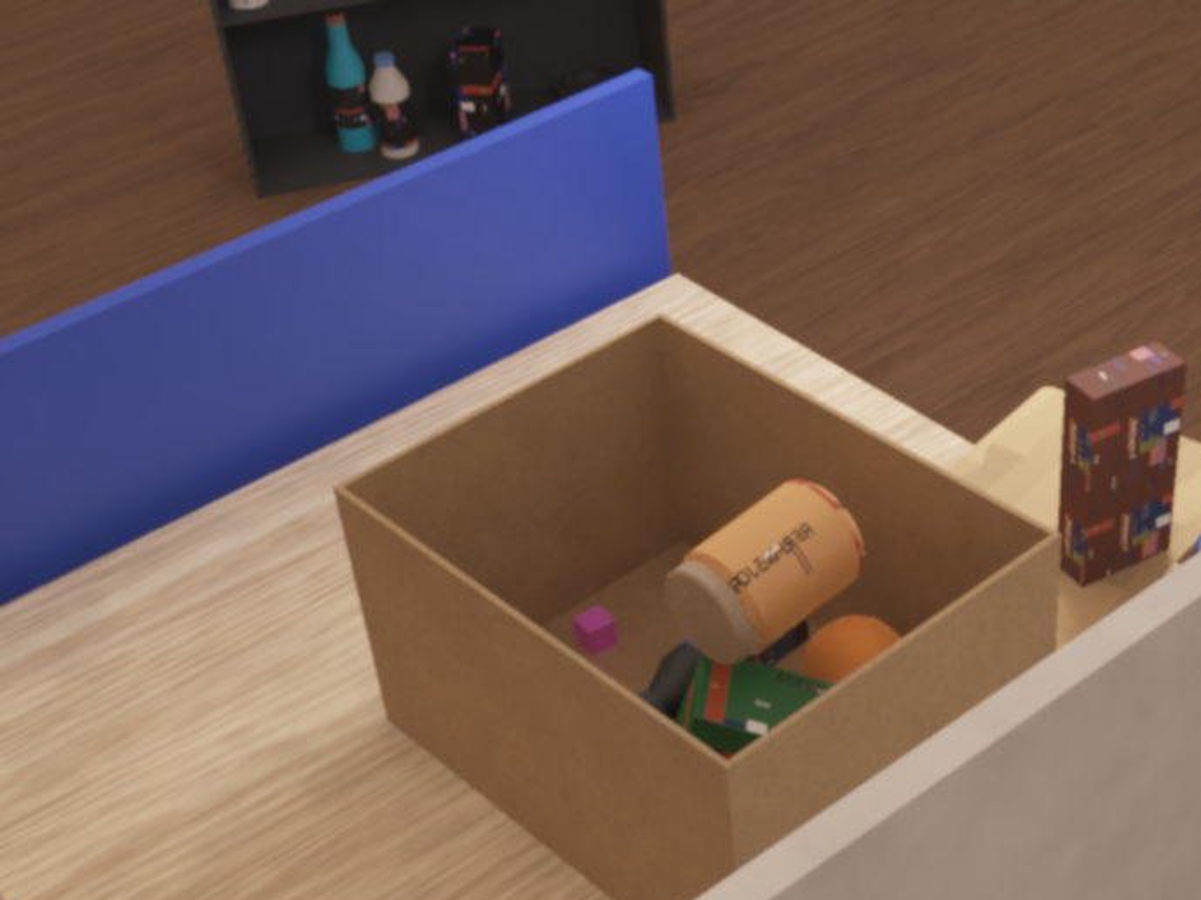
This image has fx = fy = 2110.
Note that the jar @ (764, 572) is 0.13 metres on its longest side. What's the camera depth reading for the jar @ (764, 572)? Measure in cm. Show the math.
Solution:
Actual size = 13.0 cm (your figure)
Edges: (685, 632), (845, 511)
Size in the image = sqrt((845 - 685)^2 + (632 - 511)^2) = 201 px
Distance from the camera = focal length * actual size / size in the image = 2110 * 13.0 / 201 = 136.5 cm
